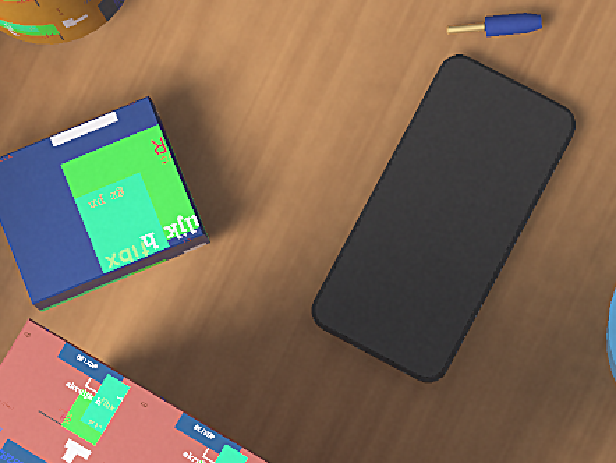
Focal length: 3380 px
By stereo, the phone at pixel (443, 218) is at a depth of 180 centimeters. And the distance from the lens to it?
180 centimeters
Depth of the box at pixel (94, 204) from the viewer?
179 centimeters
